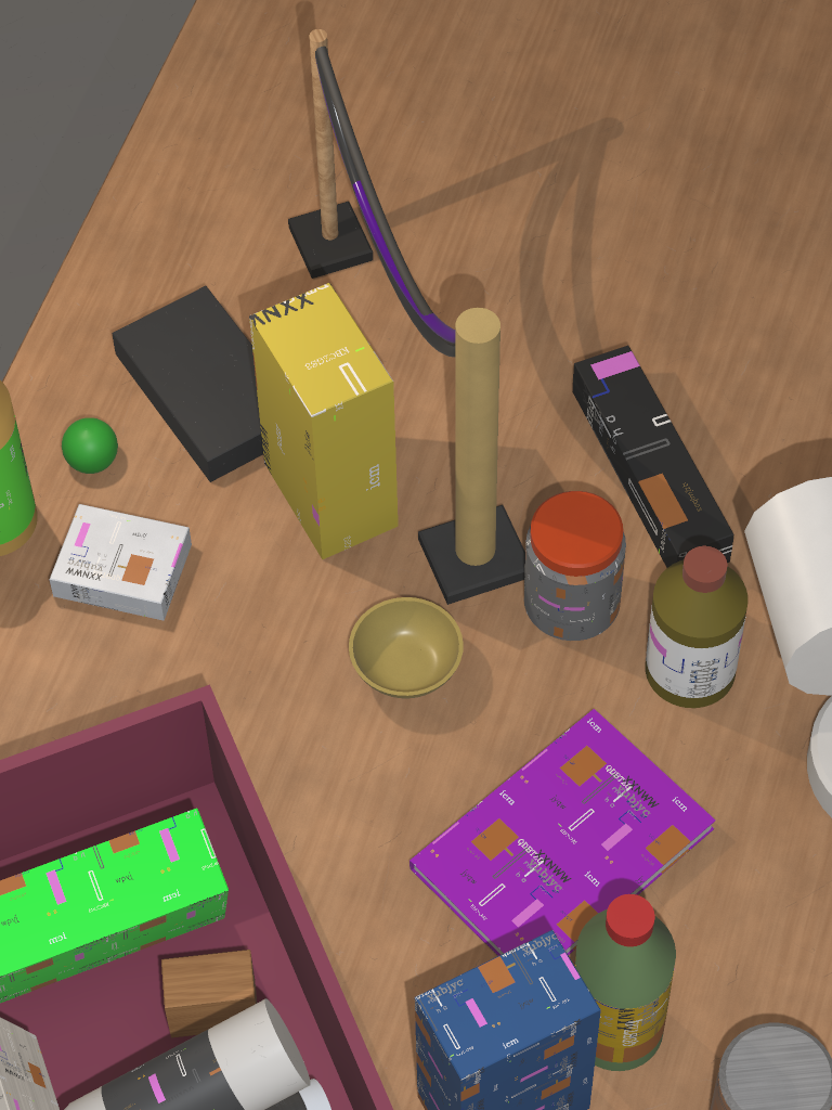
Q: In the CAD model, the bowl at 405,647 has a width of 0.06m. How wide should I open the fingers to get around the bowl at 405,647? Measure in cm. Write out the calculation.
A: True span = 6.0 cm (given)
So the width is 6.0 cm.
